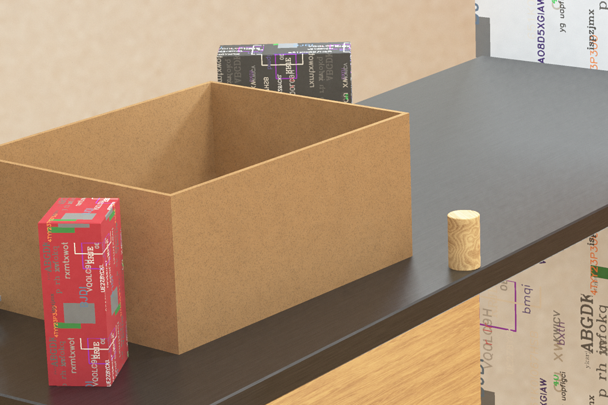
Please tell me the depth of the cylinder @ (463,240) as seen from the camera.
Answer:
~267 cm.
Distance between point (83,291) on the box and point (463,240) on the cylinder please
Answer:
~52 cm.
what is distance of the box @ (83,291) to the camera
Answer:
~234 cm.
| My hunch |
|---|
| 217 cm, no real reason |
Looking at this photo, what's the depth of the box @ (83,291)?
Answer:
~234 cm.
